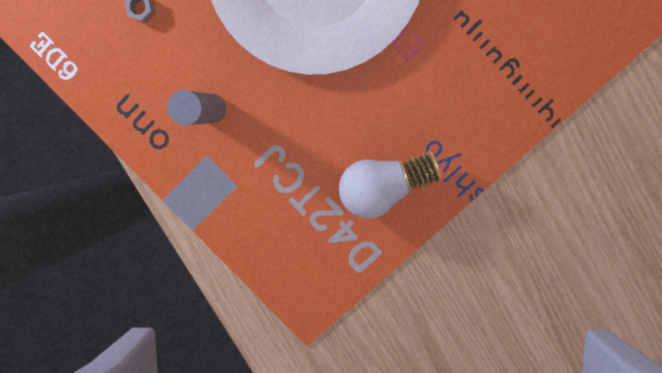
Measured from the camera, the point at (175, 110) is 338 mm away.
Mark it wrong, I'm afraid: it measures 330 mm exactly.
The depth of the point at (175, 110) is 330 mm.
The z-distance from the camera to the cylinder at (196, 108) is 329 mm.
